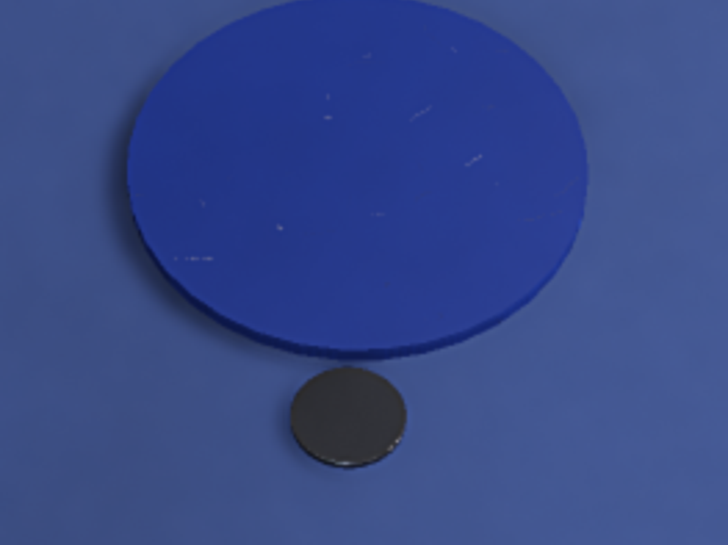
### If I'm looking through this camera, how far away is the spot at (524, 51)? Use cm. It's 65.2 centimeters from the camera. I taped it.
65.2 centimeters

